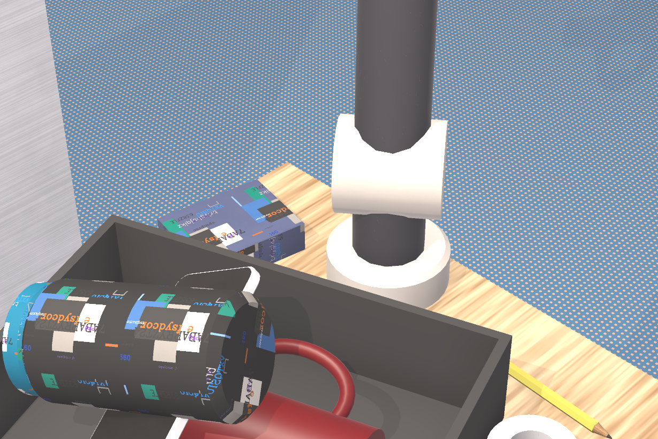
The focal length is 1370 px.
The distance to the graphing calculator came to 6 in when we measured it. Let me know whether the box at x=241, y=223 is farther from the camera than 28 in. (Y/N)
Y.
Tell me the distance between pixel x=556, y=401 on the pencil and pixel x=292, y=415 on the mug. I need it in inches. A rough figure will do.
8 in.
